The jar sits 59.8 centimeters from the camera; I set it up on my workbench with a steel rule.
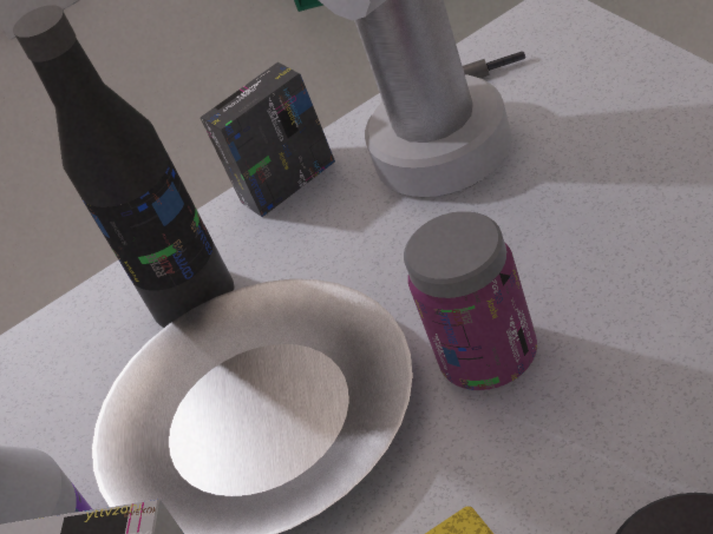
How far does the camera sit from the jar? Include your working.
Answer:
Distance = 59.8 cm (as stated)
So the depth is 59.8 cm.
